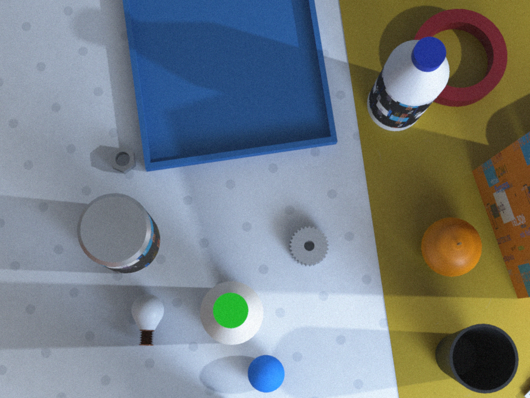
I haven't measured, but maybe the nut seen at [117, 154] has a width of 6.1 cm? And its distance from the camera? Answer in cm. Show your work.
True size ≈ 2.8 cm
Endpoints: (113, 167), (133, 152)
Size in pixels = √((133 - 113)² + (167 - 152)²) = 25 px
Focal length ≈ 870 px
Distance = focal length × true size / size in pixels = 870 × 2.8 / 25 = 97.4 cm
